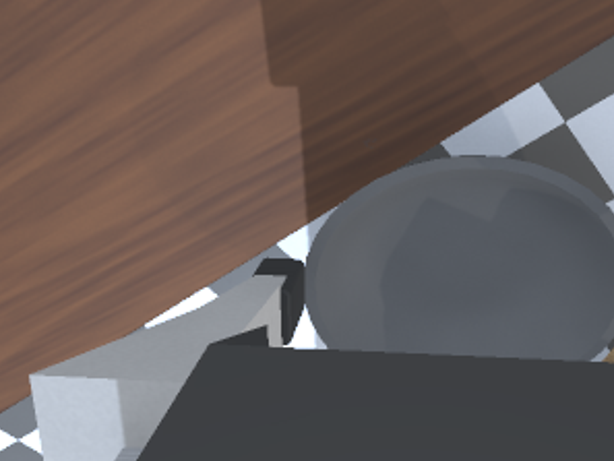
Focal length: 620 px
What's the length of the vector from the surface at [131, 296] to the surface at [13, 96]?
6.4 cm
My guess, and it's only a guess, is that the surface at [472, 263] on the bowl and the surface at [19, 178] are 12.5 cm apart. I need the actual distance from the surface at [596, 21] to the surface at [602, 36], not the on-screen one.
0.4 cm
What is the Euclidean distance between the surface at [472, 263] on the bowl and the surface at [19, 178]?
11.6 cm
